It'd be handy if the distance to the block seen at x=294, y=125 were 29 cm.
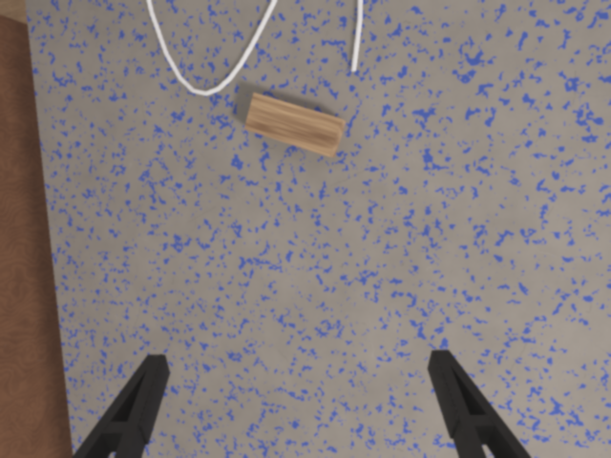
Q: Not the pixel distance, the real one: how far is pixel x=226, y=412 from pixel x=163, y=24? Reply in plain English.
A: Going straight from pixel x=226, y=412 to pixel x=163, y=24 covers 39 cm.
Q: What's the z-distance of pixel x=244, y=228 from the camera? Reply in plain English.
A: The range from the camera to pixel x=244, y=228 is 39 cm.
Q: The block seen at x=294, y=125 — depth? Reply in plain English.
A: The block seen at x=294, y=125 is at a depth of 35 cm.
